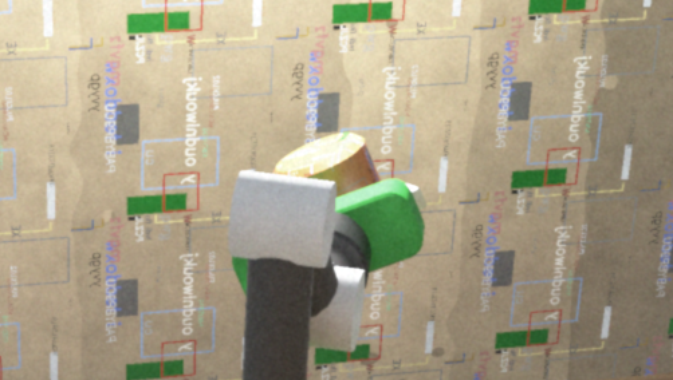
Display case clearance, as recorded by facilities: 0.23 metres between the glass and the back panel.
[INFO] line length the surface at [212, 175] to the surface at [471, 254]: 0.32 metres
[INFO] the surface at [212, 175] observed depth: 2.43 metres
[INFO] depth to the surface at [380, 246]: 1.8 metres
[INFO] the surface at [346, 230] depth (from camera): 1.76 metres
